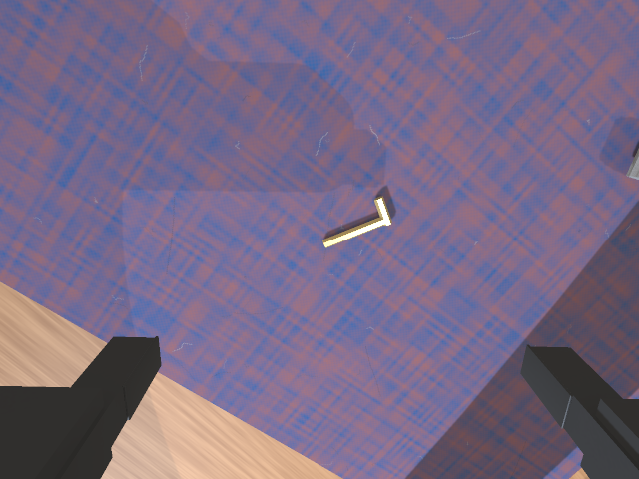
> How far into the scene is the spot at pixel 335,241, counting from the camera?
Somewhere near 225 mm.
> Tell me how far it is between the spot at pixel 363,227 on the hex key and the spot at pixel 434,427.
148 mm
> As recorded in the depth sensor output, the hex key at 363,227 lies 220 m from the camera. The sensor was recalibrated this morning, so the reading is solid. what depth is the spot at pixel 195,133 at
The camera is 209 mm from the spot at pixel 195,133.
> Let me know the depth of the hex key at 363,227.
Roughly 224 mm. The 220 m figure must have the wrong number or unit.
